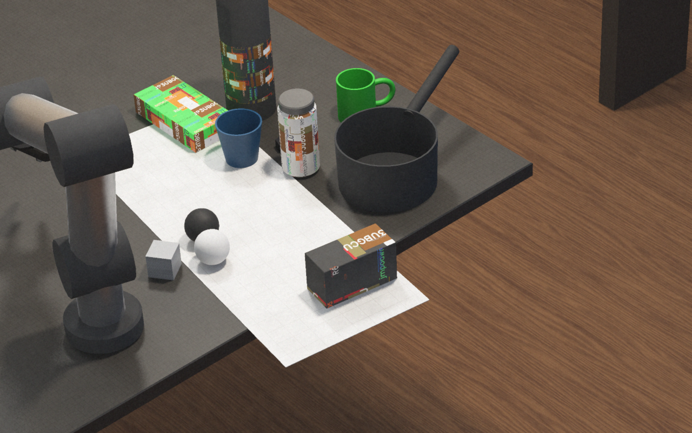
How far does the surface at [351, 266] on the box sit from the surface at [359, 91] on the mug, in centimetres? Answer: 46 cm
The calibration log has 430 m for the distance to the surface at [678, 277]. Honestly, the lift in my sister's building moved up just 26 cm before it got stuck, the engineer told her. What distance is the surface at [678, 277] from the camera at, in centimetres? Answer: 430 m can't be right. It looks like about 430 cm.
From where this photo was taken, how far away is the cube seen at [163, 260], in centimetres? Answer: 315 cm
